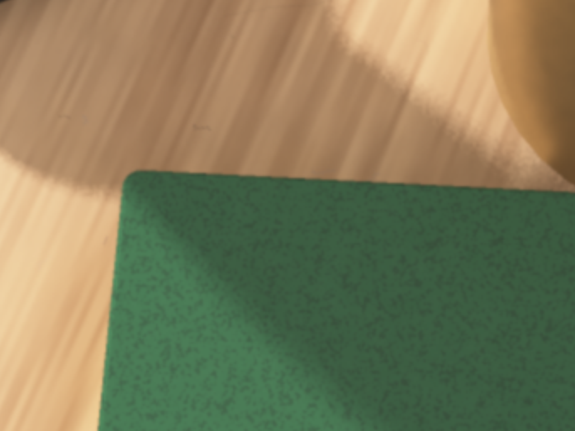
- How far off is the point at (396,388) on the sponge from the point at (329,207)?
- 3.5cm
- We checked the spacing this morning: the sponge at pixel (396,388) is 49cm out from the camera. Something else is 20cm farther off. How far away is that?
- 69cm
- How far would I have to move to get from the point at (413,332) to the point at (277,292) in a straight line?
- 2.4cm
